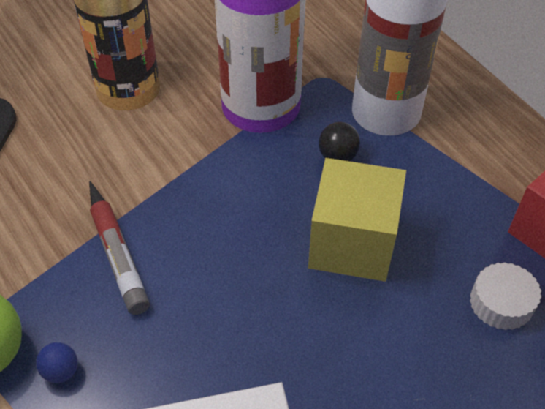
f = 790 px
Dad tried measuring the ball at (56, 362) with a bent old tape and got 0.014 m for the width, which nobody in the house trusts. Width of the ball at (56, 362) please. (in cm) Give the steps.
Distance from the camera ≈ 53.2 cm
Edge pixels: (42, 377), (71, 348)
Apparent size = √((71 - 42)² + (377 - 348)²) = 41 px
True size = distance from the camera × apparent size / focal length = 53.2 × 41 / 790 = 2.8 cm
